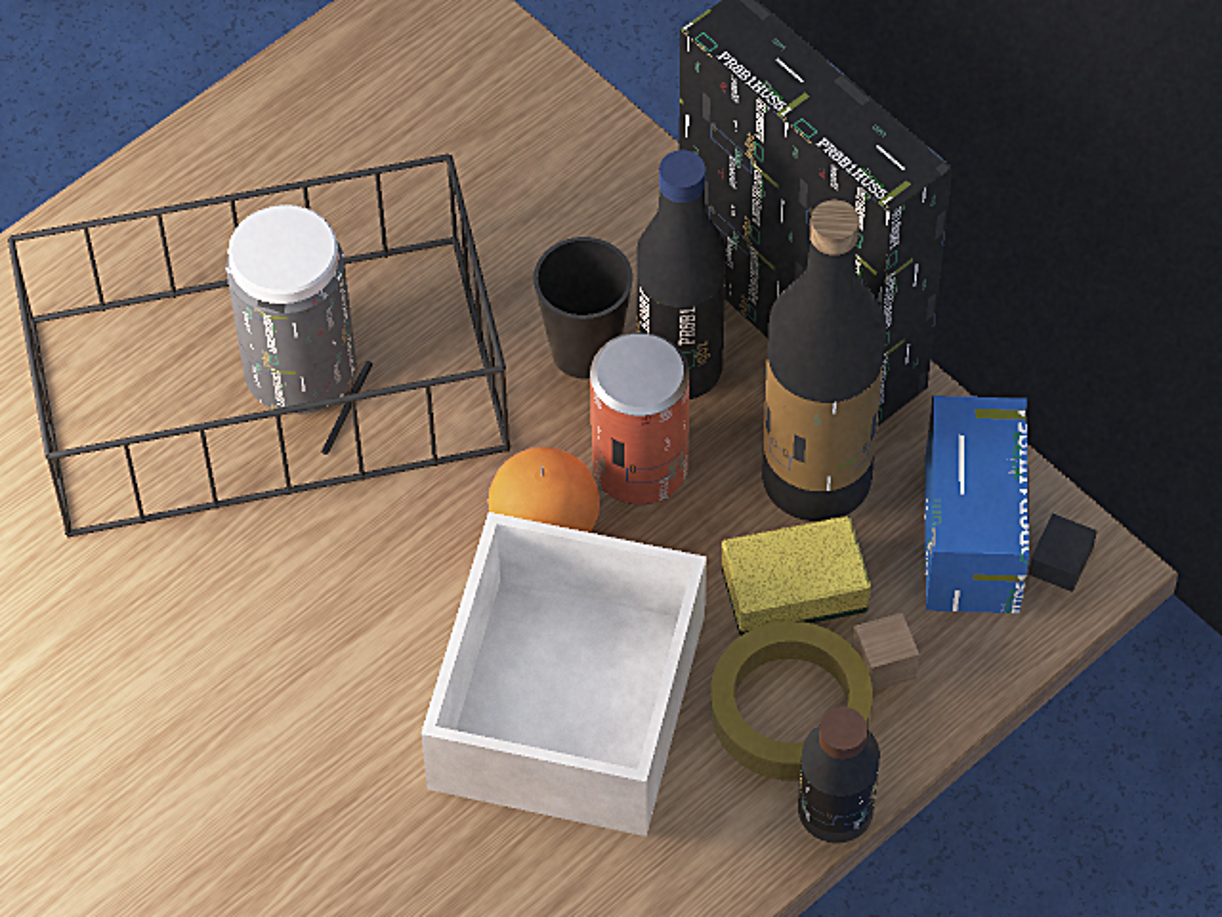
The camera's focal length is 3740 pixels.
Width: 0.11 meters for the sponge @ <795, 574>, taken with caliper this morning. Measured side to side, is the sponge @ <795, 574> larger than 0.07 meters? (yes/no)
Yes.
